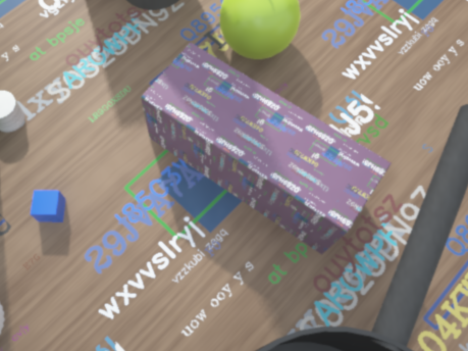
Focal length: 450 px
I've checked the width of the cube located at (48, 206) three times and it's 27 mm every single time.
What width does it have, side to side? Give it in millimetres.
27
